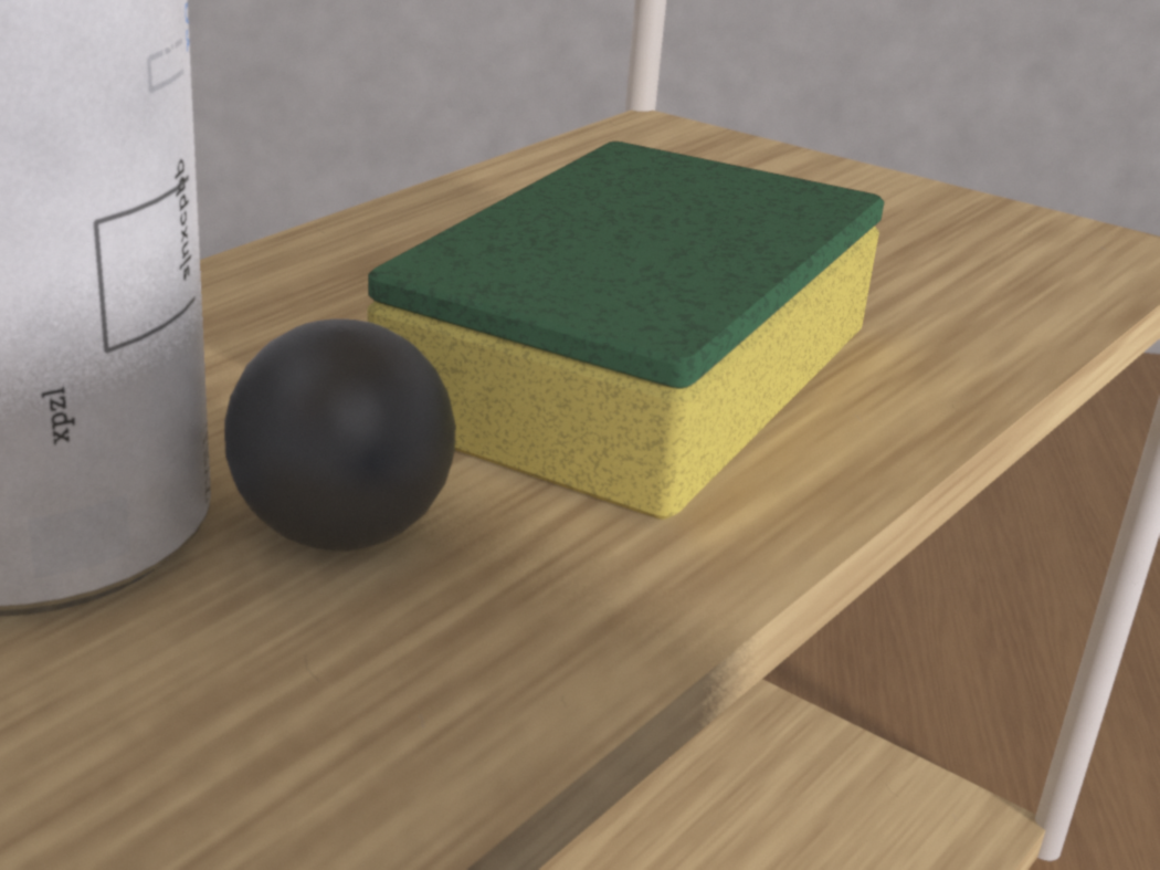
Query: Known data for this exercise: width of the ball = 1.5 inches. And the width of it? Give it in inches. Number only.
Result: 1.5
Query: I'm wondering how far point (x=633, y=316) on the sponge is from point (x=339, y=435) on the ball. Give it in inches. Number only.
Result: 2.6
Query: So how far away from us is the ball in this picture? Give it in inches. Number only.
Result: 9.3
